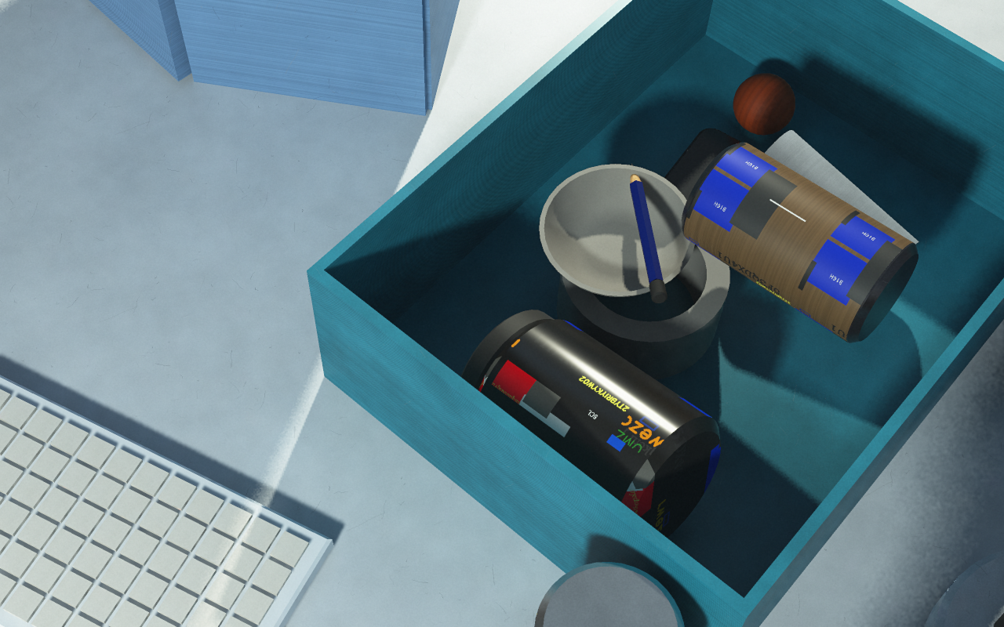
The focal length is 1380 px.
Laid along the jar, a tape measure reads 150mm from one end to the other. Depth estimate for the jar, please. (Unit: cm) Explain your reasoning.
Physical span = 15.0 cm (from the question)
Edges: (496, 327), (705, 490)
Apparent span = √((705 - 496)² + (490 - 327)²) = 265 px
Distance = focal length × physical span / apparent span = 1380 × 15.0 / 265 = 78.1 cm
